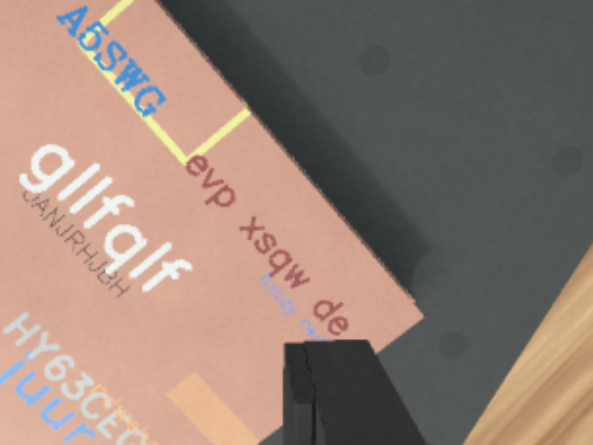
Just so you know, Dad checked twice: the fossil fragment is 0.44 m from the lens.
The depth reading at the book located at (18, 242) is 0.236 m.
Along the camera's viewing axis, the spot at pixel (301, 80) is 0.244 m out.
